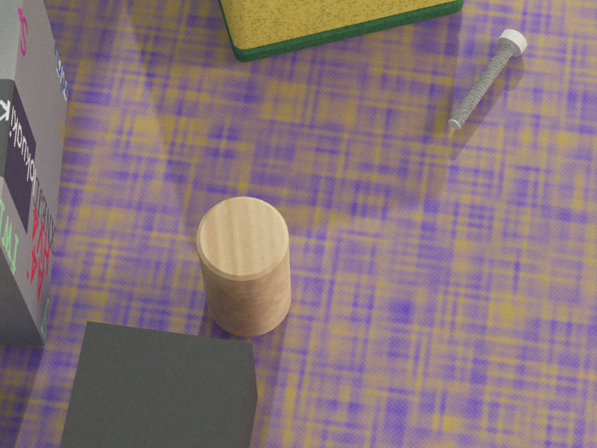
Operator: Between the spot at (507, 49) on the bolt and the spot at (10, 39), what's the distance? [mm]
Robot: 143 millimetres
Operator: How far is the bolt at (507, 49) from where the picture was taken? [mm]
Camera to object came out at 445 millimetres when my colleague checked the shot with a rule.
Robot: 445 millimetres
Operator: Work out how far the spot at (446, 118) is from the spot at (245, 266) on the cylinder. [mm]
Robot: 89 millimetres
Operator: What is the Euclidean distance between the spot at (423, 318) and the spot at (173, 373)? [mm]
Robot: 78 millimetres
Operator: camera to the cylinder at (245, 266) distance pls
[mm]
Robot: 382 millimetres
